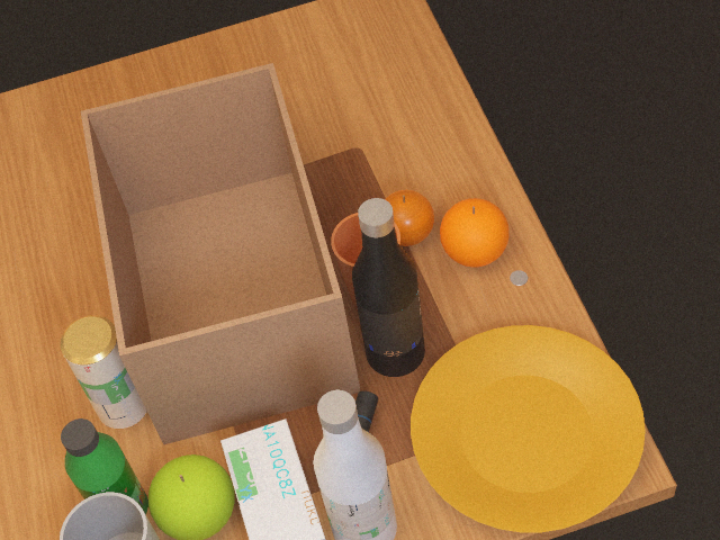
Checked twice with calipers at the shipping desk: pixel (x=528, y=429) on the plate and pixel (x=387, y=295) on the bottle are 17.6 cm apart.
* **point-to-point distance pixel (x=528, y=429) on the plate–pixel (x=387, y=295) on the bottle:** 17.6 cm.
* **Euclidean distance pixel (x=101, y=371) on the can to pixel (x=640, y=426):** 44.6 cm.
